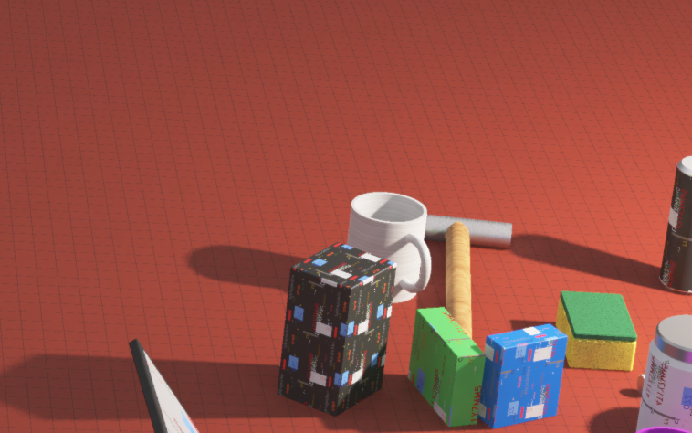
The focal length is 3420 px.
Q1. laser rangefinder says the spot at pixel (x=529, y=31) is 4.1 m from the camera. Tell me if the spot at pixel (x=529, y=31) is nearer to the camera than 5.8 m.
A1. Yep.

